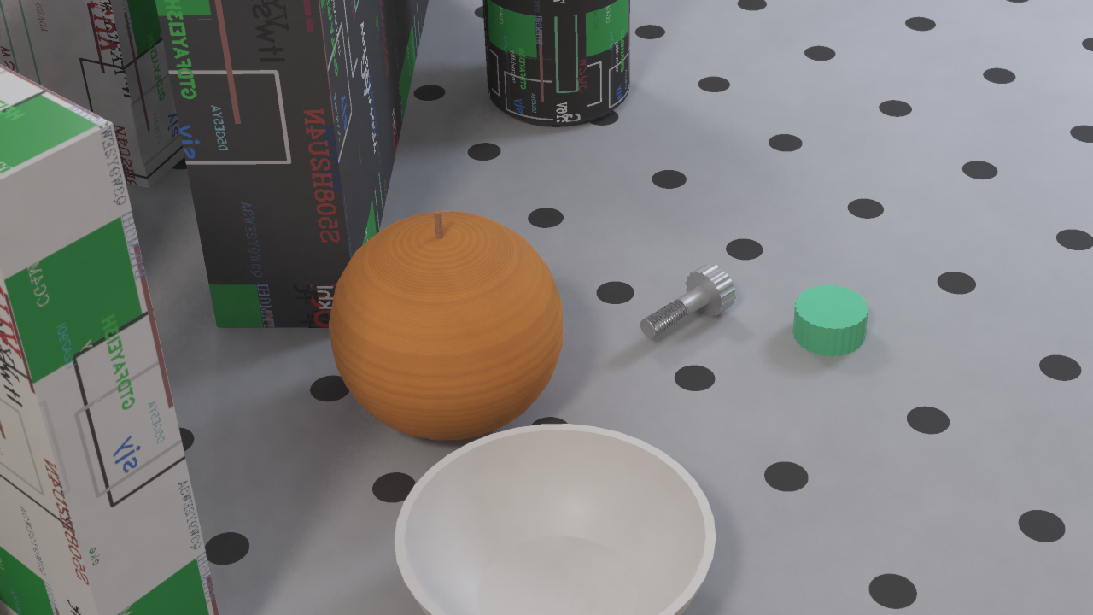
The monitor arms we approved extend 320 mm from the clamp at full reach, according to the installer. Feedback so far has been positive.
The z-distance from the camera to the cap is 610 mm.
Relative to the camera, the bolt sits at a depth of 624 mm.
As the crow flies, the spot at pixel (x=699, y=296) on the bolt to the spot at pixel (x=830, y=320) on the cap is 50 mm.
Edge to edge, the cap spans 26 mm.
